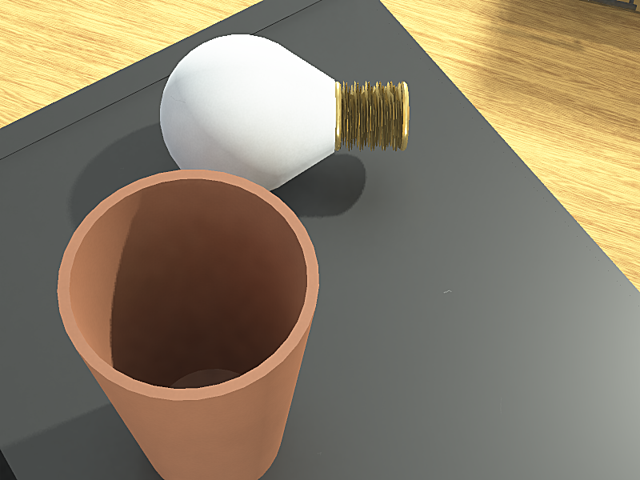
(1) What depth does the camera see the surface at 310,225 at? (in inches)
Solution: approximately 17 inches
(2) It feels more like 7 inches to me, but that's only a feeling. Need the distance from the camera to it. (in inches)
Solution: approximately 17 inches
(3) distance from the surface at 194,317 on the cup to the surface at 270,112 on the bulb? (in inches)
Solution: approximately 3 inches
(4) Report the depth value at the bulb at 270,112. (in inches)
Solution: approximately 16 inches
